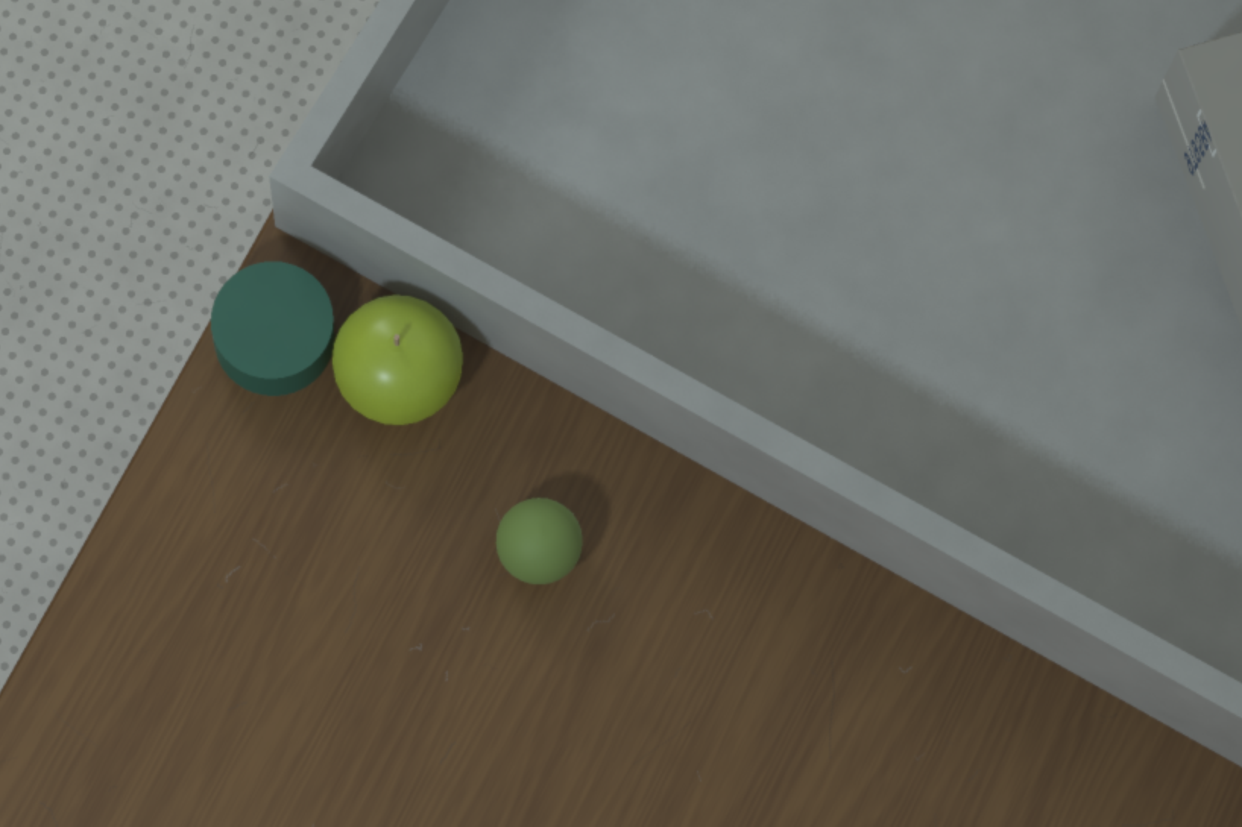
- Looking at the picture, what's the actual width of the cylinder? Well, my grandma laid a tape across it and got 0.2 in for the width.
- 0.2 in can't be right. It looks like about 0.2 feet.
